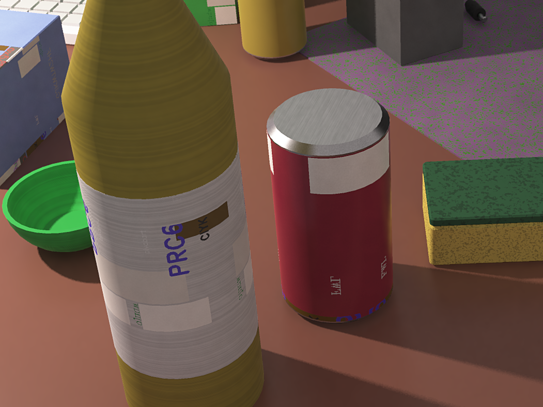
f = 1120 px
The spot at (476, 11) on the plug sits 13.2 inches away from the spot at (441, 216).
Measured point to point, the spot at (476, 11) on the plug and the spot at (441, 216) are 13.2 inches apart.
